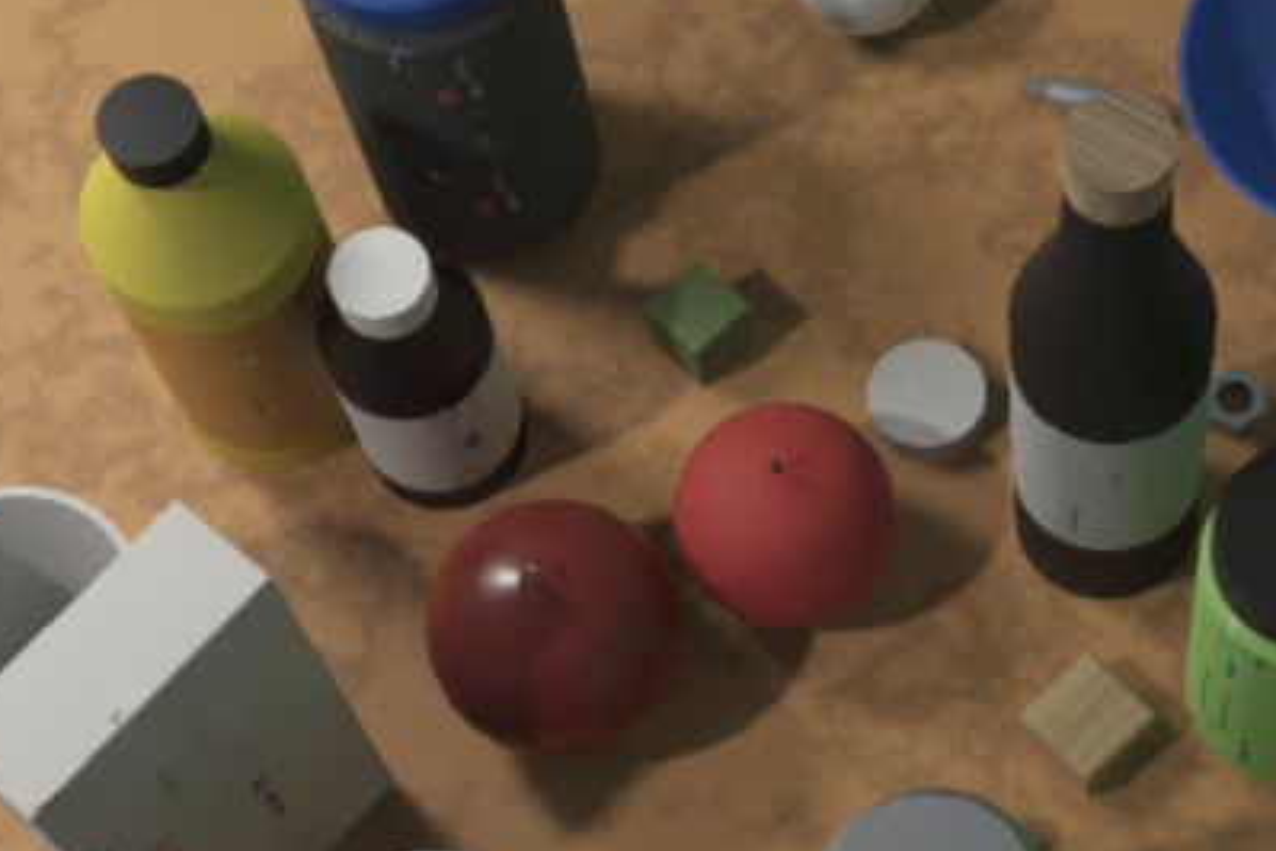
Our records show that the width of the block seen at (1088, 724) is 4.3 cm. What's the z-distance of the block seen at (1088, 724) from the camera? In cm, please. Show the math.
Real size ~ 4.3 cm (given)
Opposite edges: (1053, 687), (1125, 760)
Size in pixels = sqrt((1125 - 1053)**2 + (760 - 687)**2) = 103 px
Focal length ~ 3110 px
Depth = focal length * real size / size in pixels = 3110 * 4.3 / 103 = 129.8 cm
